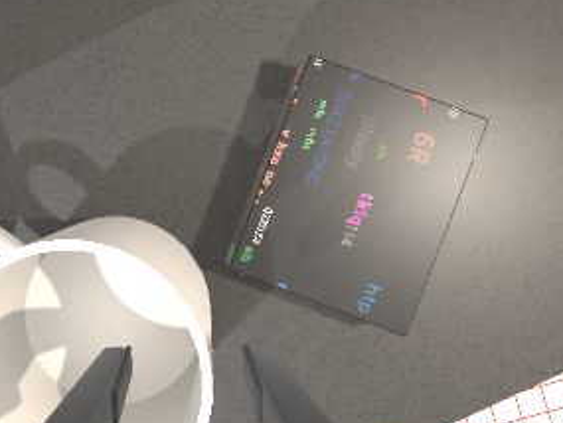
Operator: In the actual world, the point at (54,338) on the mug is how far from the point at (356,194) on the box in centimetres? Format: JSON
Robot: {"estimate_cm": 14.3}
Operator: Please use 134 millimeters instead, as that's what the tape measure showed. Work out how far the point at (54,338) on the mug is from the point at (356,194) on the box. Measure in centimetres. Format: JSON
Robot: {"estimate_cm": 13.4}
